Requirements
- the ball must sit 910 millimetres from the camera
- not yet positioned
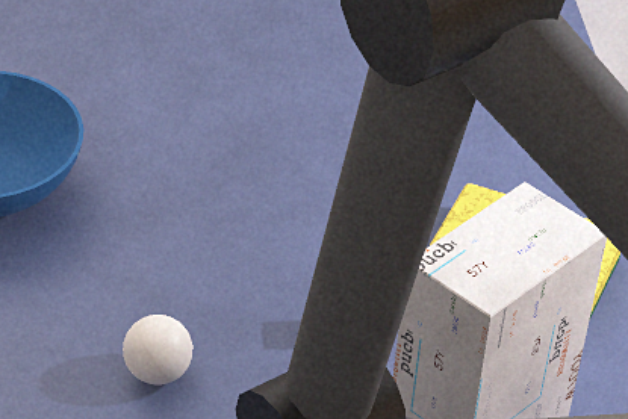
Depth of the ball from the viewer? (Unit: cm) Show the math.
Real size: about 4.1 cm
Edges: (123, 349), (191, 349)
Apparent size = 191 - 123 = 68 px
Focal length: about 1990 px
Distance from the camera = focal length * real size / apparent size = 1990 * 4.1 / 68 = 120.0 cm
